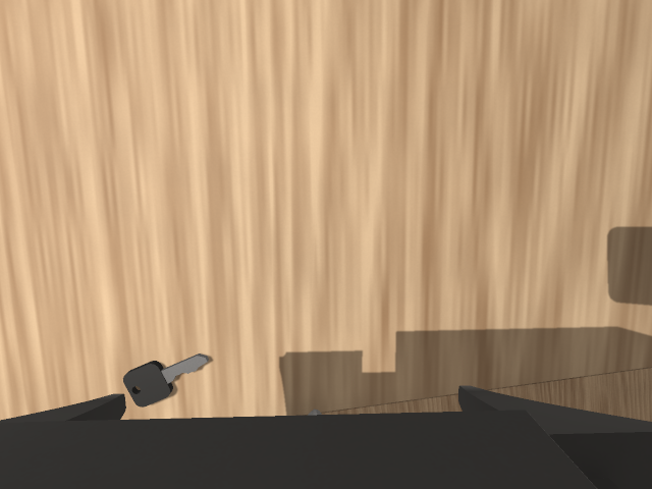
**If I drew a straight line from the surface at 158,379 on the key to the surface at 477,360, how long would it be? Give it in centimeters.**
about 15.2 centimetres

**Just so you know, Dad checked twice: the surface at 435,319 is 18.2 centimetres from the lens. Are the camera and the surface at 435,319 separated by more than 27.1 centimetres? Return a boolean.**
false

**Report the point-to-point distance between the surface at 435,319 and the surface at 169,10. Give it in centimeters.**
about 17.9 centimetres

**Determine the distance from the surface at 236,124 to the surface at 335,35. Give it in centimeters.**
about 5.7 centimetres

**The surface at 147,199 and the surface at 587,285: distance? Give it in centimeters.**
about 20.6 centimetres

